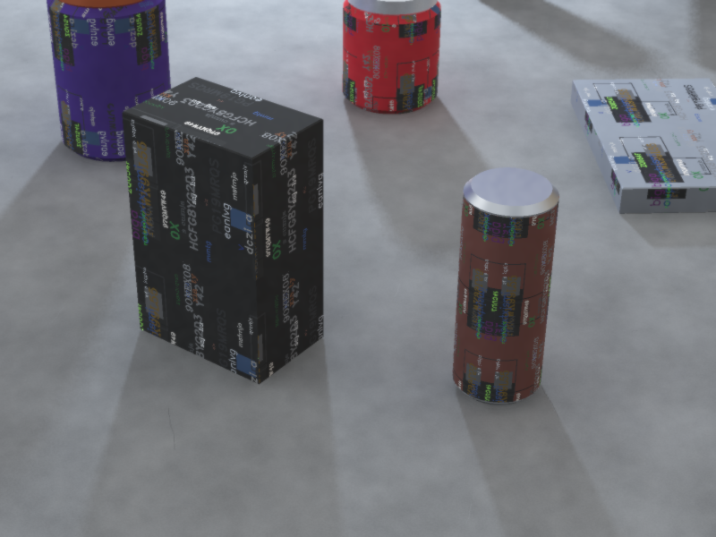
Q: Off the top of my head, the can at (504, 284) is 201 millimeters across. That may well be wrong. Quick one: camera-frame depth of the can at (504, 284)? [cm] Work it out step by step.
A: True size ~ 5.2 cm
Opposite edges: (457, 281), (549, 290)
Size in the image = sqrt((549 - 457)**2 + (290 - 281)**2) = 92 px
Focal length ~ 1390 px
Distance from the camera = focal length * true size / size in the image = 1390 * 5.2 / 92 = 78.6 cm
